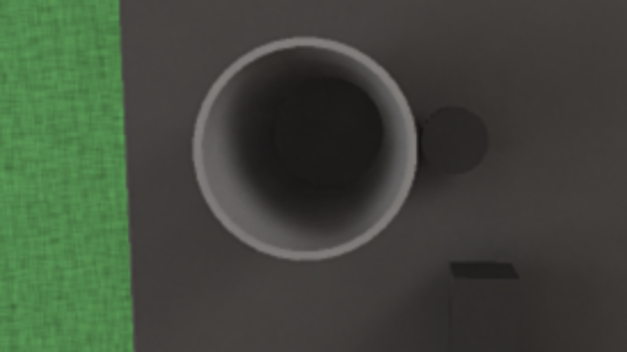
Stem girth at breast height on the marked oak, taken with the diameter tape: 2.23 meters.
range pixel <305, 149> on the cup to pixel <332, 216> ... 0.061 meters
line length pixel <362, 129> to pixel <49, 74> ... 0.86 meters
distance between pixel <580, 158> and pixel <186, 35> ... 0.194 meters
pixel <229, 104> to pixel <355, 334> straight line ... 0.145 meters
